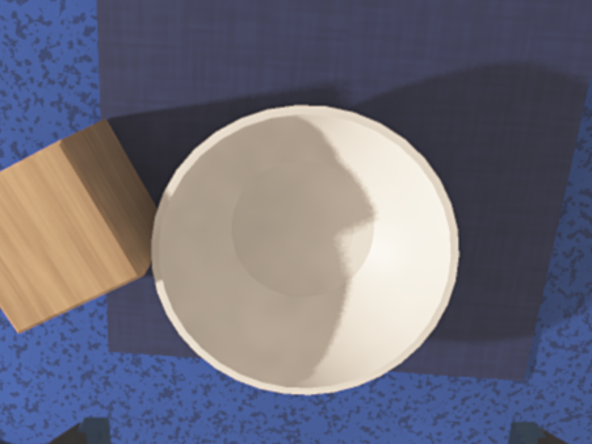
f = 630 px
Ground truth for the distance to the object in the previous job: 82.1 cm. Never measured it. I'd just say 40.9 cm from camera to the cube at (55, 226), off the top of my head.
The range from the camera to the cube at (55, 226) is 22.5 cm.
